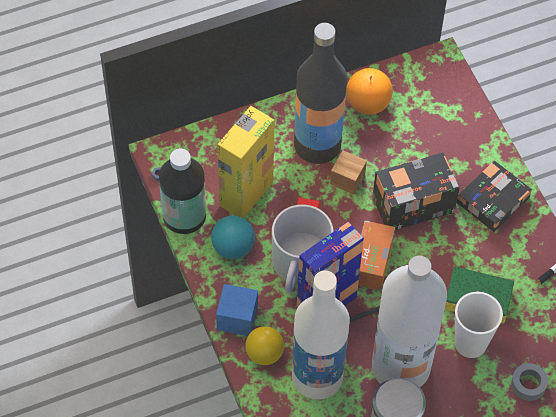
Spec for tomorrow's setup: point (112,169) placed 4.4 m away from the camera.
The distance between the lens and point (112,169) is 3.4 m.
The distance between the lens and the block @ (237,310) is 2.4 m.
